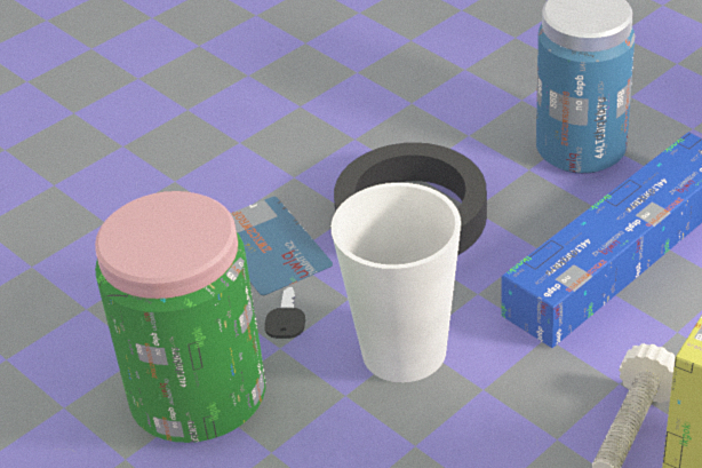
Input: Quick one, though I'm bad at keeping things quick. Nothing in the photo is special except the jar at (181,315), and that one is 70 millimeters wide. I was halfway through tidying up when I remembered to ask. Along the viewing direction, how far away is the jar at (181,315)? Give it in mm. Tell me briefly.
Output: In camera coordinates, the jar at (181,315) has a depth of 695 millimeters.
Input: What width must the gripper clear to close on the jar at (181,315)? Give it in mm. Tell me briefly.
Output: The physical width of the jar at (181,315) comes out to 70 millimeters.
